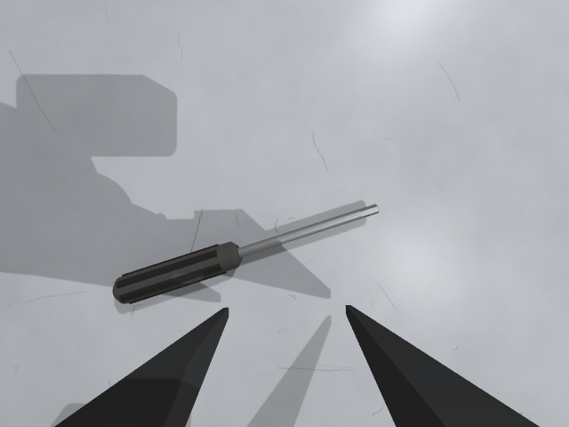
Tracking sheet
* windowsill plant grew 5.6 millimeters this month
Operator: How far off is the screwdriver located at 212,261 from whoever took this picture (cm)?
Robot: approx. 12.4 centimeters
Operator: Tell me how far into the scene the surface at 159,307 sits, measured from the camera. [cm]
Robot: approx. 14 centimeters
